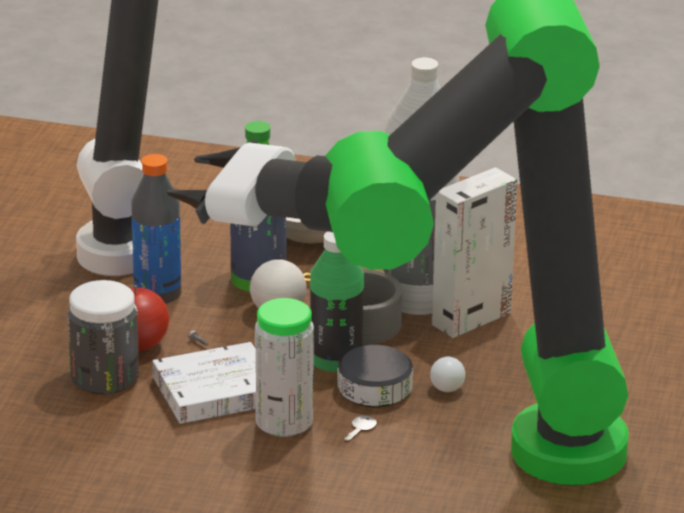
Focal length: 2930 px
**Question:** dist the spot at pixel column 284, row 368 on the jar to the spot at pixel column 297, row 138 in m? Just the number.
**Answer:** 2.4

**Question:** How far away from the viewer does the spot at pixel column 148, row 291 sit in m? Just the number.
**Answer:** 3.39

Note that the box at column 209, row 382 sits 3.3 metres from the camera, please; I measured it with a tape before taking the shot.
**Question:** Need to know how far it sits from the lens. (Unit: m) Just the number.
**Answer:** 3.3

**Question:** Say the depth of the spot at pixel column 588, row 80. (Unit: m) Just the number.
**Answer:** 2.93

